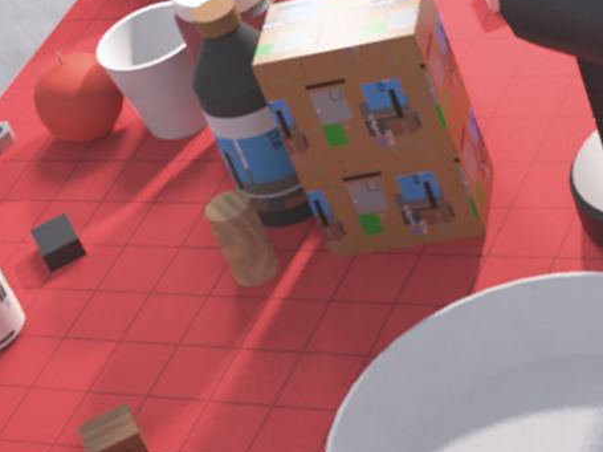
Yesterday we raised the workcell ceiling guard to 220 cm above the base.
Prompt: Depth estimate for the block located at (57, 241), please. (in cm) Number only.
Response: 141.6

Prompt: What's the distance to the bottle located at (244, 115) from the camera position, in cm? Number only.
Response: 130.8

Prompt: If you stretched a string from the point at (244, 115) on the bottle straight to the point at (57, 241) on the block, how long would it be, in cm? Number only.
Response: 19.5

